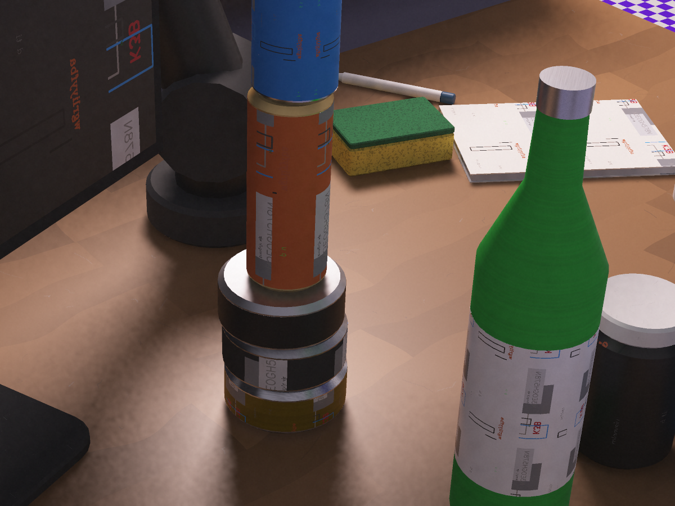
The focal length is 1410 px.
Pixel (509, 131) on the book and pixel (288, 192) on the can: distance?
50.2 cm.

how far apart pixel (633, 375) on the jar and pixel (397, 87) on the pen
57.5 cm.

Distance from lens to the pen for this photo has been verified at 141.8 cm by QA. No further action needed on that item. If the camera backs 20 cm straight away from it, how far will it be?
161.8 cm.

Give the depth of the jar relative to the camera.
90.4 cm.

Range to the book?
134.6 cm.

